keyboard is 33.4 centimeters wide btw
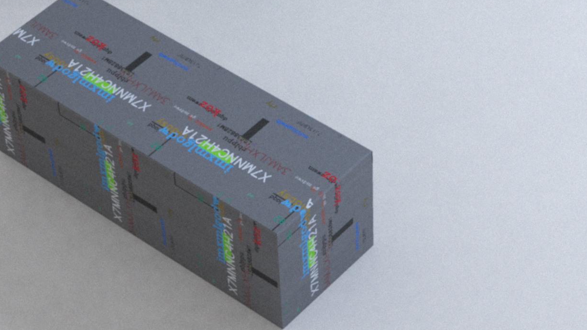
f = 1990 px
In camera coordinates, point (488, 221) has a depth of 106 centimeters.
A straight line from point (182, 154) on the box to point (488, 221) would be 17.3 centimeters long.
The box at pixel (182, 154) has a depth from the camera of 100.2 centimeters.
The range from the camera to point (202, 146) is 100.5 centimeters.
